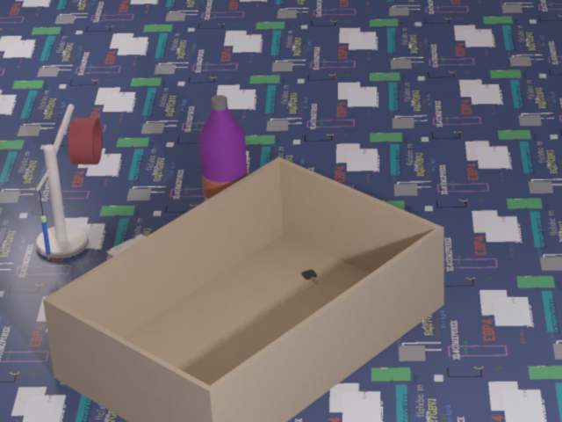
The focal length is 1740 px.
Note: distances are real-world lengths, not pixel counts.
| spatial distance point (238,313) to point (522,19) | 1.33 metres |
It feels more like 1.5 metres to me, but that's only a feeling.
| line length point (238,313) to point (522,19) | 1.33 metres |
